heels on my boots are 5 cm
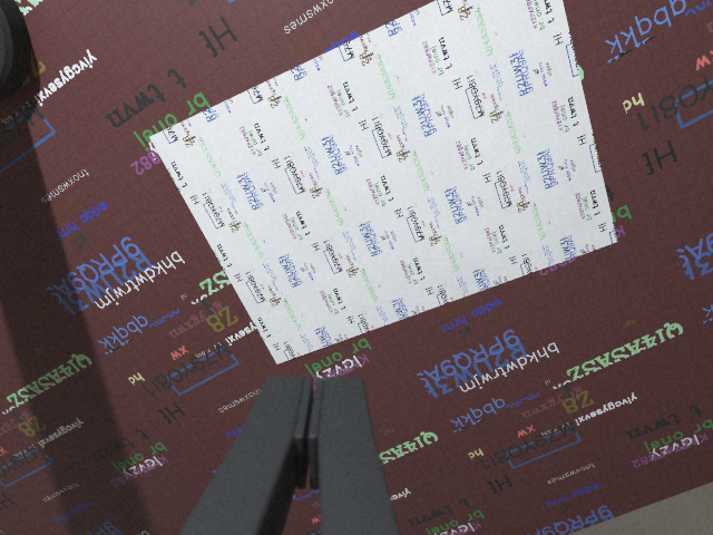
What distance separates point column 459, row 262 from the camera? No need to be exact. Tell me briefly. 35 cm.
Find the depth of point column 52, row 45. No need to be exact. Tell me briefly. 31 cm from the camera.
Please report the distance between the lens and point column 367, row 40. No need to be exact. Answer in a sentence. The depth is 30 cm.
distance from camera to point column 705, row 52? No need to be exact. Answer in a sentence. The depth is 30 cm.
